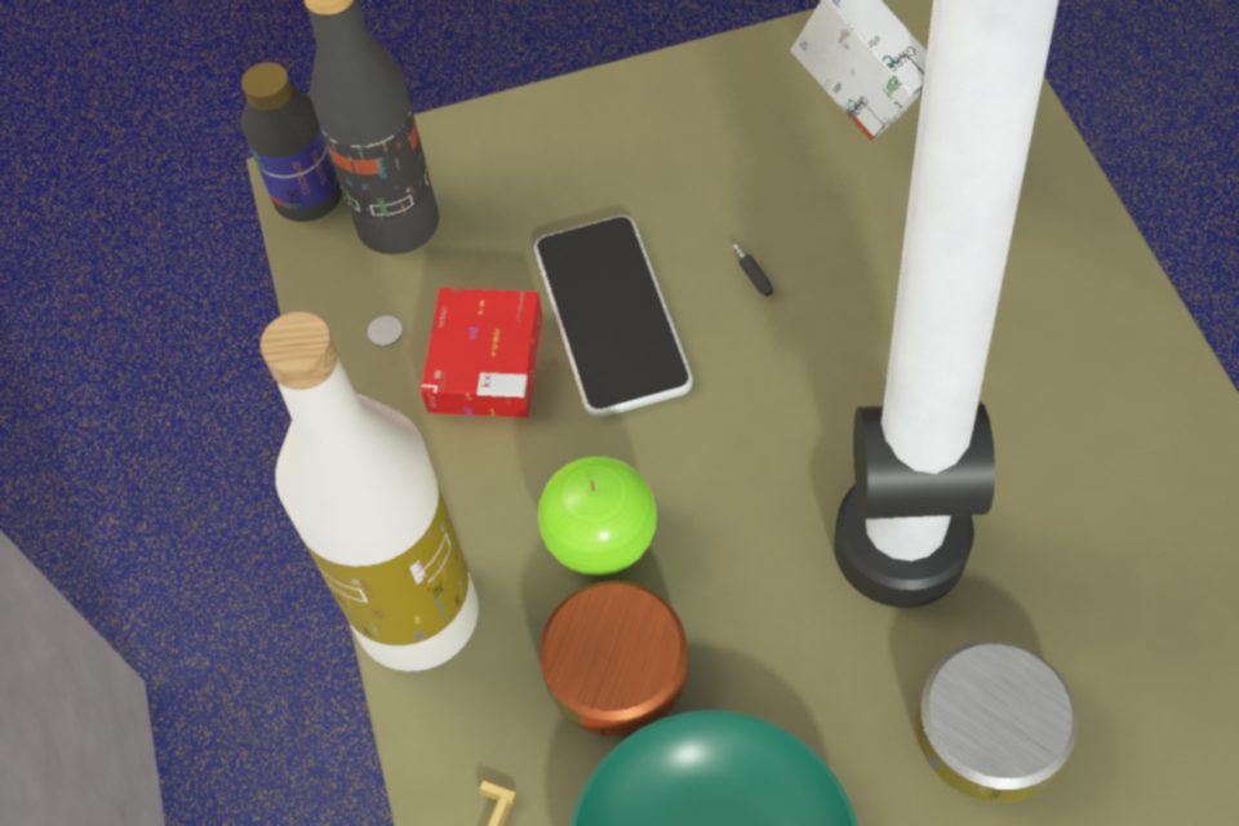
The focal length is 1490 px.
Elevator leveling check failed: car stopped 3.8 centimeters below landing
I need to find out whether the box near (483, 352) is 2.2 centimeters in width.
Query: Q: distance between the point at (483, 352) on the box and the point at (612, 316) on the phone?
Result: Roughly 9.3 centimeters.
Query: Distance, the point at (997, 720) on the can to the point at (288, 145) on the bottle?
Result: Roughly 58 centimeters.
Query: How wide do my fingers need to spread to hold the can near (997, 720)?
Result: Roughly 8.3 centimeters.
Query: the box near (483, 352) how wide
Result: Roughly 7.2 centimeters.
